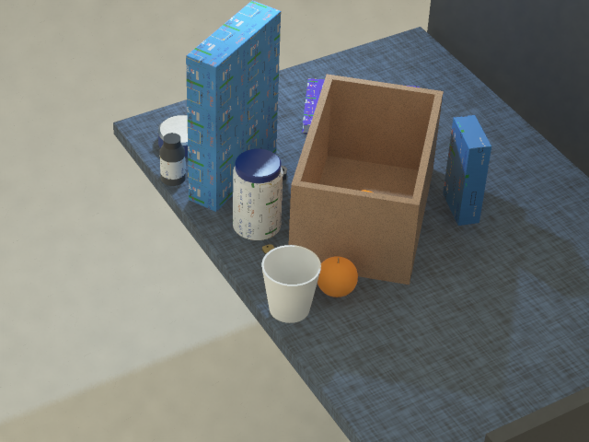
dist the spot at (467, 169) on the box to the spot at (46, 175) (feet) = 5.1
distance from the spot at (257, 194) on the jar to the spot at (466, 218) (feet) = 1.2
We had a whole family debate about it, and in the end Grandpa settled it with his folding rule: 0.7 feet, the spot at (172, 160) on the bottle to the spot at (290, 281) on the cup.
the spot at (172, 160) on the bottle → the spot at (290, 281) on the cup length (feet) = 0.7
